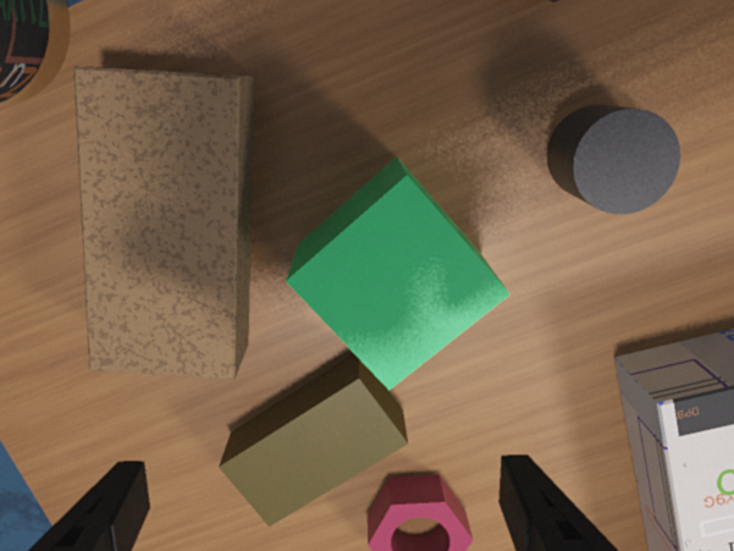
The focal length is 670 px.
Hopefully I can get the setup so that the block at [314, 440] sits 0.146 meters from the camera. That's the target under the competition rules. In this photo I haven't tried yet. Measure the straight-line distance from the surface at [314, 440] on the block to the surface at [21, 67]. 0.141 meters
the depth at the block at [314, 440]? 0.218 meters
